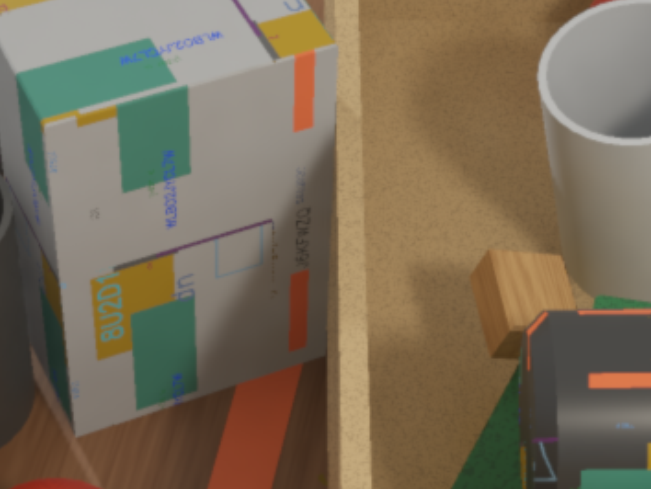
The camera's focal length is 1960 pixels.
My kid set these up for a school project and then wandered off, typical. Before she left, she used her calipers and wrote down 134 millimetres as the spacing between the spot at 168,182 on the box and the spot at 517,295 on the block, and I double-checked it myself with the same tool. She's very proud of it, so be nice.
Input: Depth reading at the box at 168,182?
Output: 667 millimetres
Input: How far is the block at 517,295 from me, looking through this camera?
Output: 705 millimetres
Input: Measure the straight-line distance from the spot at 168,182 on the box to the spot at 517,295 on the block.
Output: 134 millimetres
